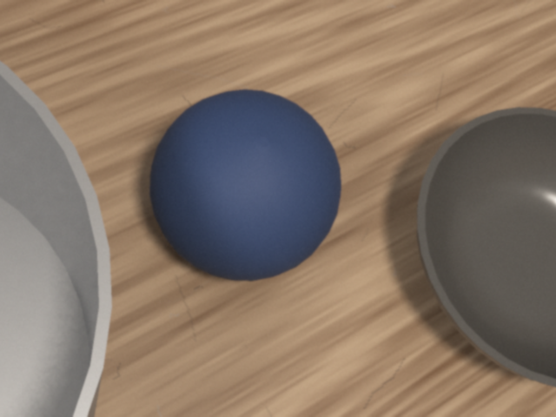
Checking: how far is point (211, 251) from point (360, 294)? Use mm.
77 mm

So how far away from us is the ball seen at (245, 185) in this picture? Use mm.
255 mm

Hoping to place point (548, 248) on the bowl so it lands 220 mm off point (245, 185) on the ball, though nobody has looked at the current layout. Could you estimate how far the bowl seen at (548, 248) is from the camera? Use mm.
338 mm

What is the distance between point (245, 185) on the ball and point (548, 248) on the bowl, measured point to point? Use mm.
150 mm

